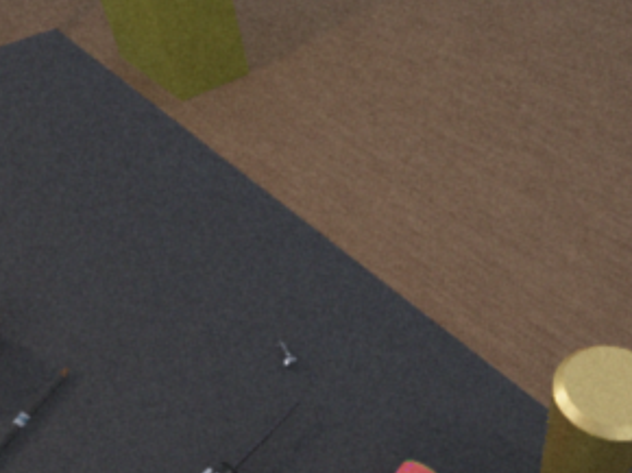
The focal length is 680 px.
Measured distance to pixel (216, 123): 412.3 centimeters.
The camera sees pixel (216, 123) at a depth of 412.3 centimeters.
